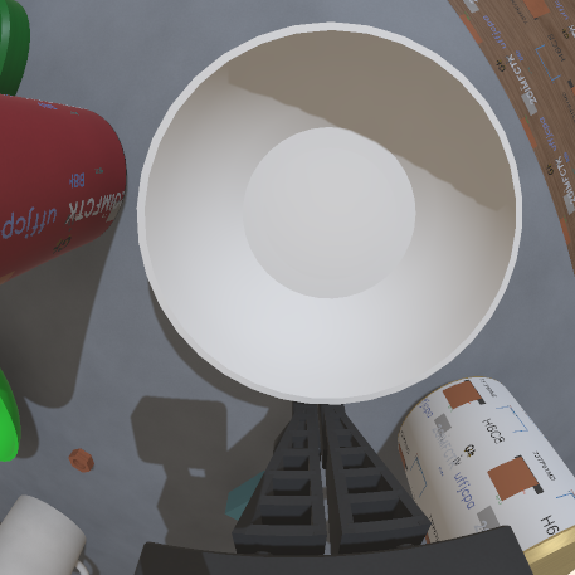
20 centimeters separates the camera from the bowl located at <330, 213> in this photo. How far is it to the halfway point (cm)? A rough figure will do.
10 centimeters
